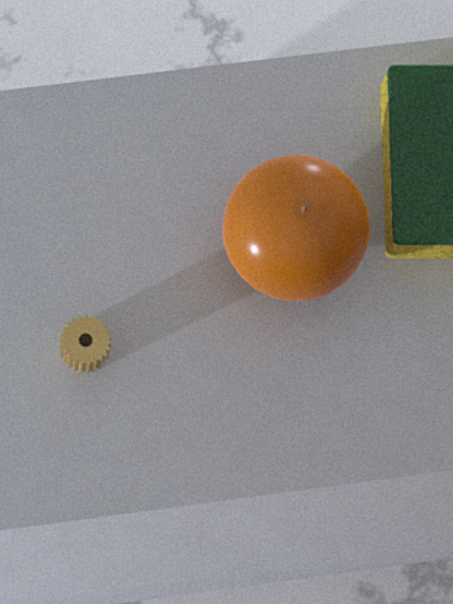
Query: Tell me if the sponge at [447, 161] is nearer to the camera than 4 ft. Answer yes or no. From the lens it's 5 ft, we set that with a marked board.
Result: no
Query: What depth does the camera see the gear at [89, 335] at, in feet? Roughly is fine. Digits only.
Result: 5
